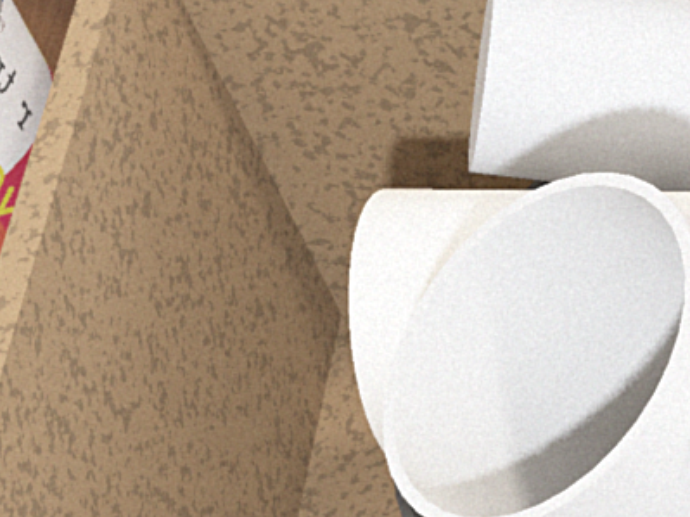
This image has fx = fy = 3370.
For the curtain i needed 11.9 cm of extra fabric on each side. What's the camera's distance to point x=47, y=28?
Close to 115.7 cm.
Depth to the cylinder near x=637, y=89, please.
Depth: 82.3 cm.
